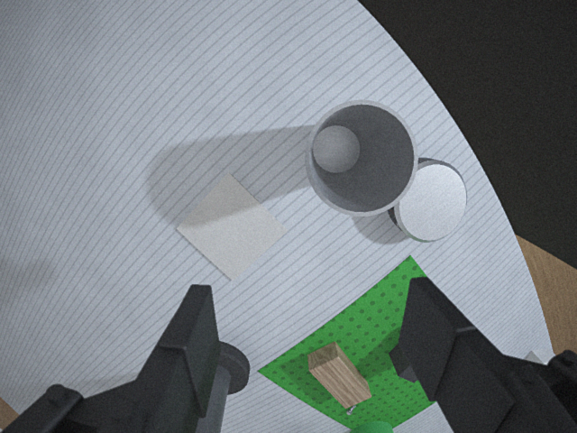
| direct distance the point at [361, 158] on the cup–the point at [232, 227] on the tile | 15 cm |
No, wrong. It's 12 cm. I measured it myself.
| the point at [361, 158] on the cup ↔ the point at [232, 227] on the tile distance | 12 cm |
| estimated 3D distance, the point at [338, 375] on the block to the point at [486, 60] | 56 cm |
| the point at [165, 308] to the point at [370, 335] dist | 21 cm |
